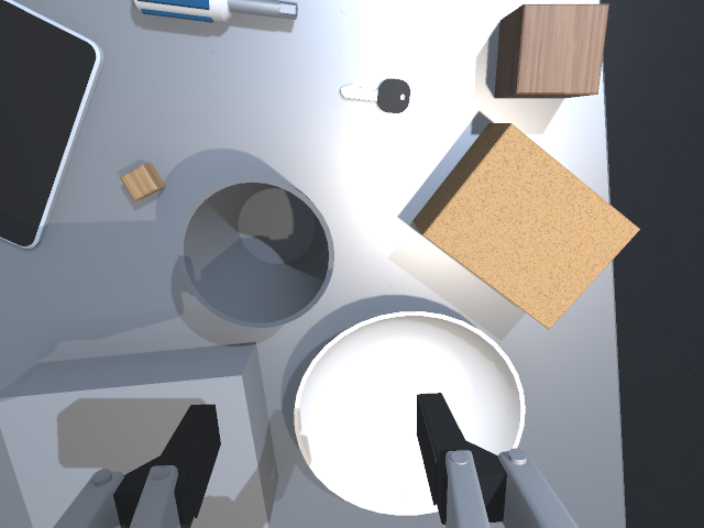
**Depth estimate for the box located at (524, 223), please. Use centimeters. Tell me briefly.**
30.4 centimeters or so.

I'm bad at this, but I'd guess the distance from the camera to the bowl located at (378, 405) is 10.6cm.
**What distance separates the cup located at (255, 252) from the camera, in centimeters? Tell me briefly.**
Estimated at 35.6 centimeters.

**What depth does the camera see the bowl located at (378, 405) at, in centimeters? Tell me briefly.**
Estimated at 38.9 centimeters.

